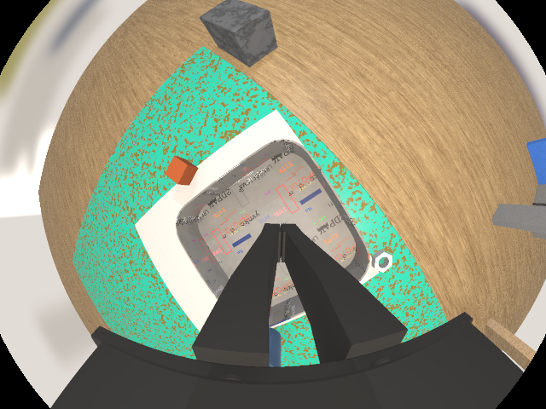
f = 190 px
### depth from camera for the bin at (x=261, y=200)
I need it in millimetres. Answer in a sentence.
The distance between the lens and the bin at (x=261, y=200) is 302 mm.

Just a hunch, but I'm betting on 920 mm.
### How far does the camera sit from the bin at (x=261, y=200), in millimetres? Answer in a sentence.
The depth of the bin at (x=261, y=200) is 302 mm.

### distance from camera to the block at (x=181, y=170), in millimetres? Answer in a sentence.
Along the camera's viewing axis, the block at (x=181, y=170) is 287 mm out.

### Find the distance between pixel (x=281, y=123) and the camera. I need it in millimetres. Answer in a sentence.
The range from the camera to pixel (x=281, y=123) is 296 mm.

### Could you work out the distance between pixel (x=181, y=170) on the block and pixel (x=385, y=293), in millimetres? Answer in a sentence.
A straight line from pixel (x=181, y=170) on the block to pixel (x=385, y=293) would be 424 mm long.

